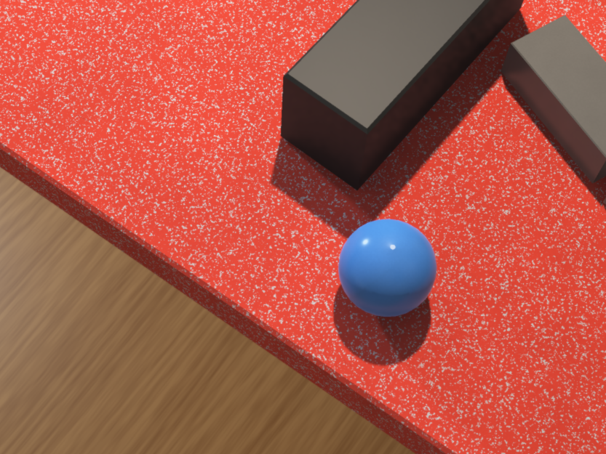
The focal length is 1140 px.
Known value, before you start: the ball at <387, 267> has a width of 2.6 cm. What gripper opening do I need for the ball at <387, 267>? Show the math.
Real size = 2.6 cm (as stated)
There's nothing to calculate: the width is 2.6 cm.
